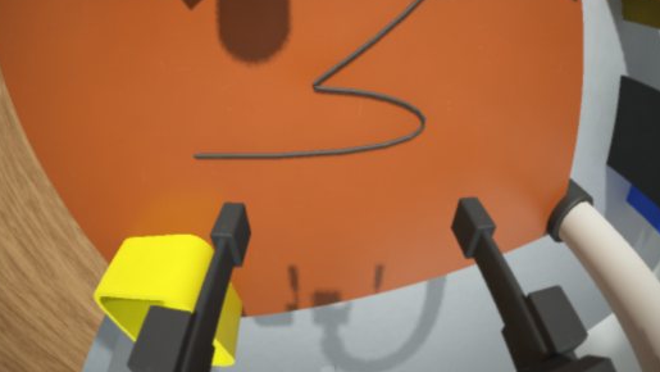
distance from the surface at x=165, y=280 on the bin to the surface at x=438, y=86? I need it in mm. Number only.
314
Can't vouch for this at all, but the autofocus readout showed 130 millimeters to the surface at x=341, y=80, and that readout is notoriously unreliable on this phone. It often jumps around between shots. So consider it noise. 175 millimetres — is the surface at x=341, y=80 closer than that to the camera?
no
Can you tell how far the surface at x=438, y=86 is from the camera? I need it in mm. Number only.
229
